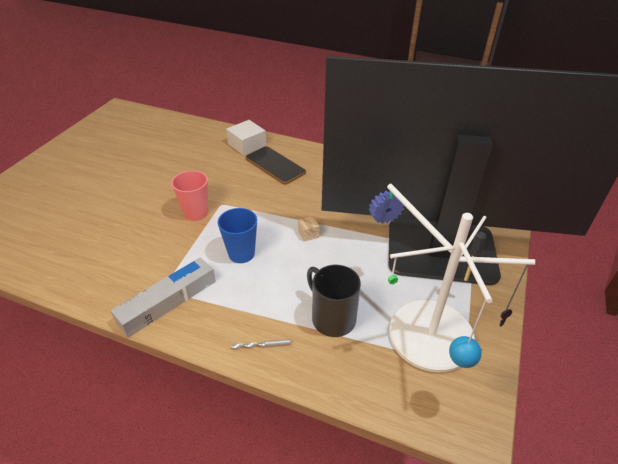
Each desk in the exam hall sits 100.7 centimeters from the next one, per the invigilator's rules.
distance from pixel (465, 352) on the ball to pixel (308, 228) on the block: 44.9 centimeters
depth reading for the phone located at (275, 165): 120.8 centimeters
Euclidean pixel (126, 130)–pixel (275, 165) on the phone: 46.7 centimeters
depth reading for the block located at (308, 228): 99.4 centimeters
